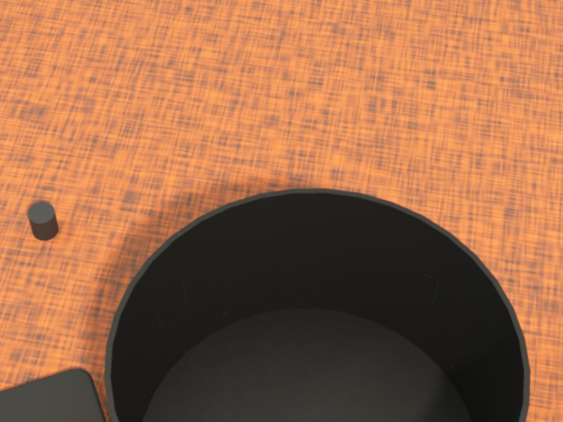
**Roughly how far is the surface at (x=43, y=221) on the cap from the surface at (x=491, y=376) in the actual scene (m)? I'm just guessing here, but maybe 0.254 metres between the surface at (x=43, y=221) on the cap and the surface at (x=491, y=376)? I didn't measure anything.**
Measured in 3D, the distance from the surface at (x=43, y=221) on the cap to the surface at (x=491, y=376) is 0.284 metres.

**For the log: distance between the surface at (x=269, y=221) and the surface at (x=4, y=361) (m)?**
From the surface at (x=269, y=221) to the surface at (x=4, y=361) it is 0.181 metres.

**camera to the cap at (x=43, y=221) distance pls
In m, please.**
The camera is separated from the cap at (x=43, y=221) by 0.722 metres.

